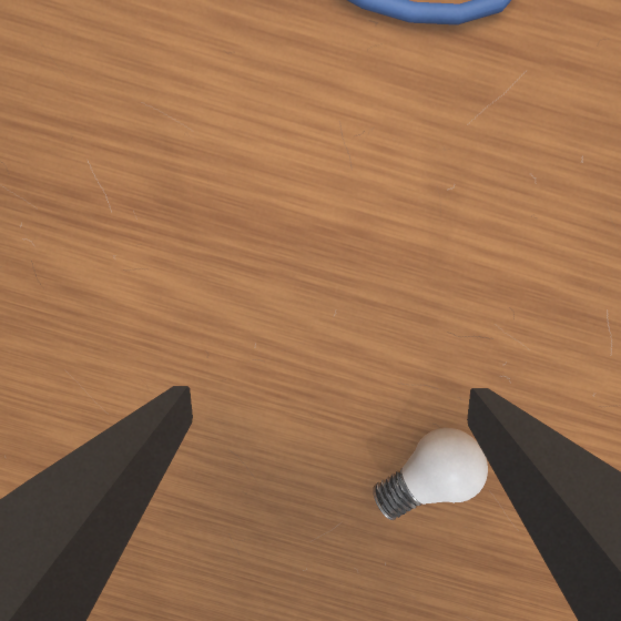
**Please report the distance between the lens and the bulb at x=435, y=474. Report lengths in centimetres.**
16.5 centimeters.

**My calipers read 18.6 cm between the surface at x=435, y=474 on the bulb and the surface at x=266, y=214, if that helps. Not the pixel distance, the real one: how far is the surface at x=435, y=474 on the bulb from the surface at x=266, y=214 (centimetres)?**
18.6 centimeters.

